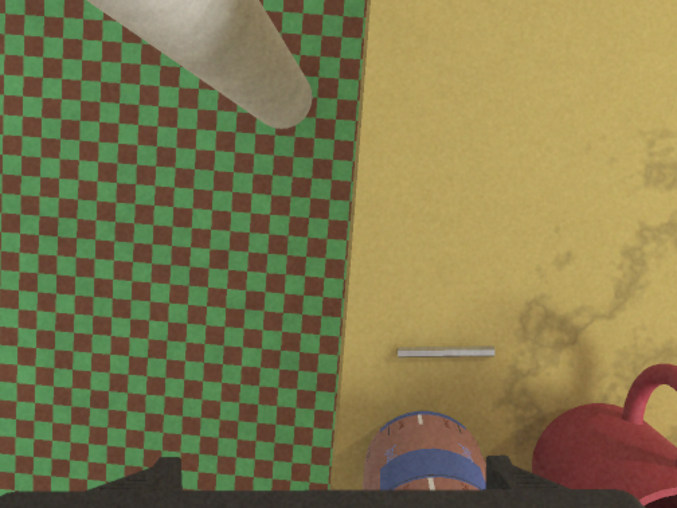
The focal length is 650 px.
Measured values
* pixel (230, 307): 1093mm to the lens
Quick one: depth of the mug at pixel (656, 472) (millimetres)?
290

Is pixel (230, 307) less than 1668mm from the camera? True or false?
true

